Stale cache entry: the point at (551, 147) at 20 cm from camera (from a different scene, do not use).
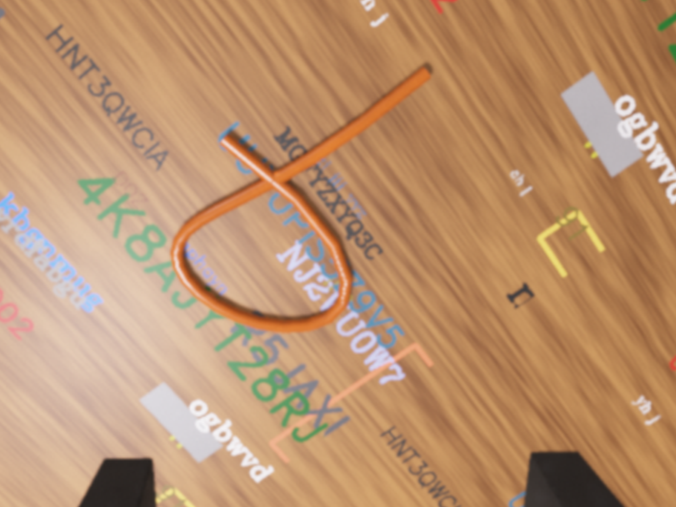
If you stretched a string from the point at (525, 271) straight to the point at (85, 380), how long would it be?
21.4 cm
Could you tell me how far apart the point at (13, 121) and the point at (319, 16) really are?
13.6 cm
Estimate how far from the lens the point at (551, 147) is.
30.7 cm
